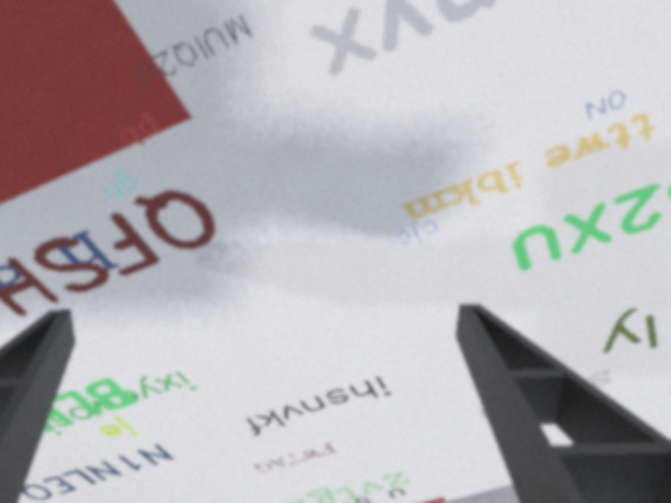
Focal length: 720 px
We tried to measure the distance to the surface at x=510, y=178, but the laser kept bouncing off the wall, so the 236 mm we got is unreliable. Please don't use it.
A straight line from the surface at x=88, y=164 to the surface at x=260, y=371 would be 67 mm long.
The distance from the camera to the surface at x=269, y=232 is 137 mm.
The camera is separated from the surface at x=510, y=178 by 135 mm.
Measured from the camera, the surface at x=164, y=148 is 121 mm away.
